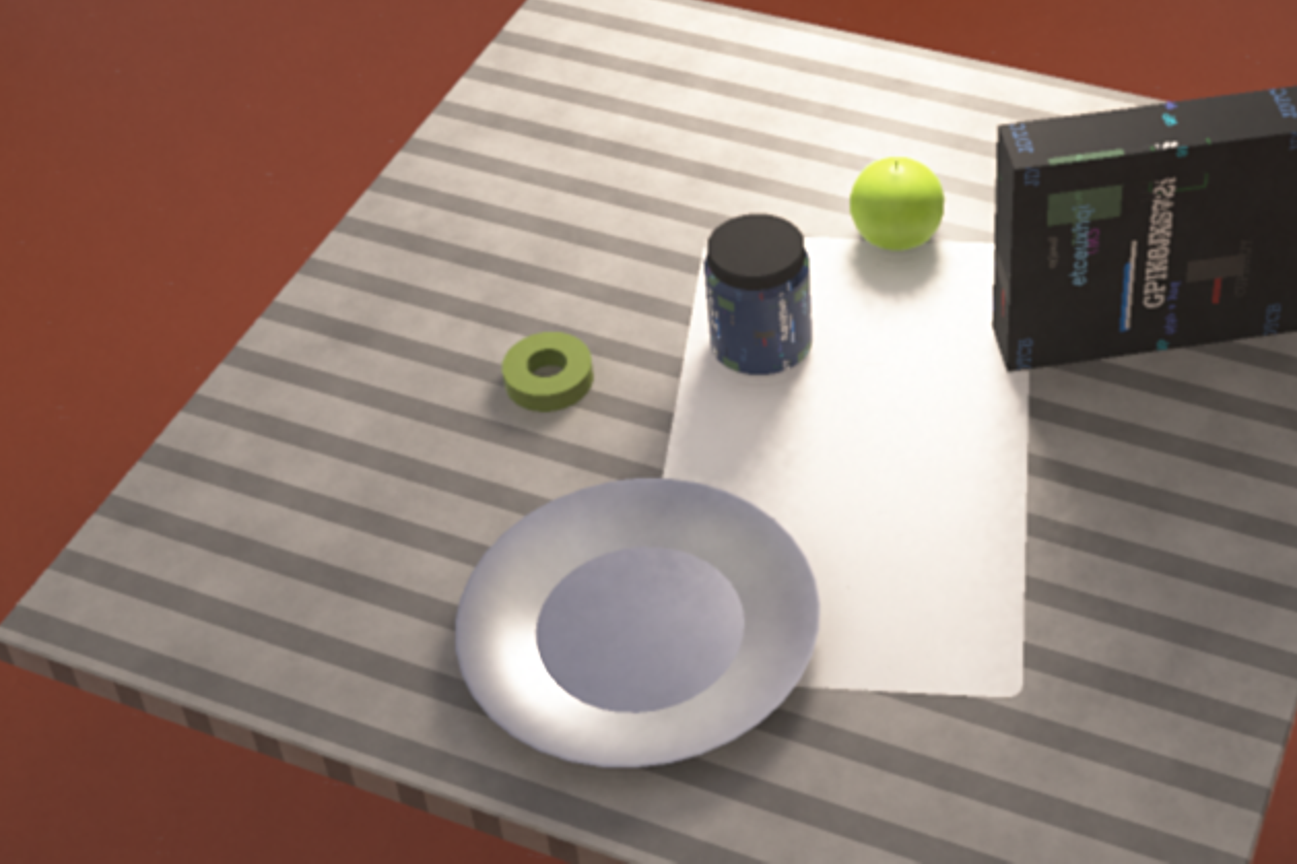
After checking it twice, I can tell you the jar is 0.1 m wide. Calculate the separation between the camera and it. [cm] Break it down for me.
Real size = 10.0 cm, as given
Endpoints: (705, 298), (810, 289)
Apparent size = sqrt((810 - 705)^2 + (298 - 289)^2) = 105 px
Focal length: about 2250 px
Depth = focal length * real size / apparent size = 2250 * 10.0 / 105 = 214.3 cm
